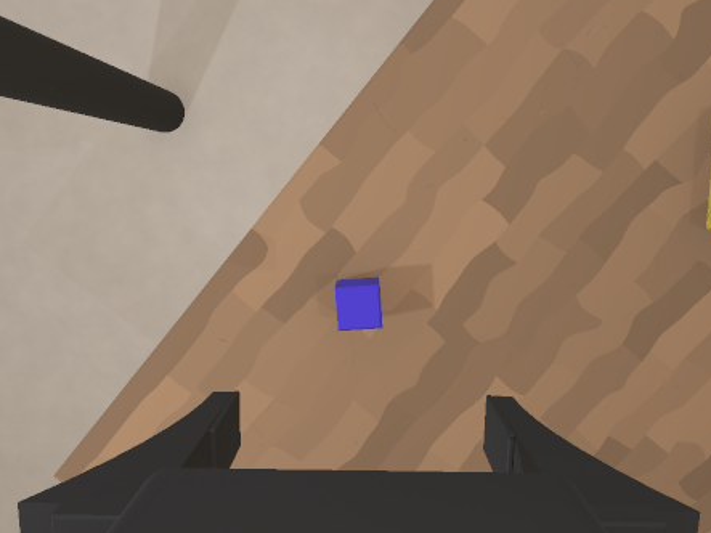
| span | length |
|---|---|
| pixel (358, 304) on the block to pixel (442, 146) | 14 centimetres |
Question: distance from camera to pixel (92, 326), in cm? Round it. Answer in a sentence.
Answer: Pixel (92, 326) sits 169 centimetres from the camera.

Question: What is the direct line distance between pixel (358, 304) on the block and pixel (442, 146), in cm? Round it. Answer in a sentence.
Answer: The segment joining pixel (358, 304) on the block and pixel (442, 146) has a length of 14 centimetres.

